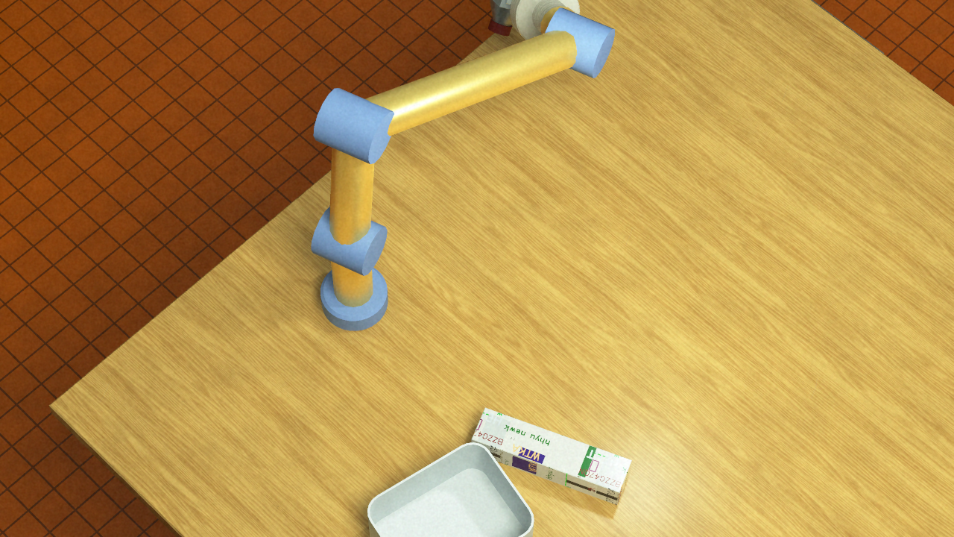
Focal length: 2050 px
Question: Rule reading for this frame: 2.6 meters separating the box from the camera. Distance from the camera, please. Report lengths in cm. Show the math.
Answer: Distance = 260.0 cm (given)
There's nothing to calculate: the depth is 260.0 cm.
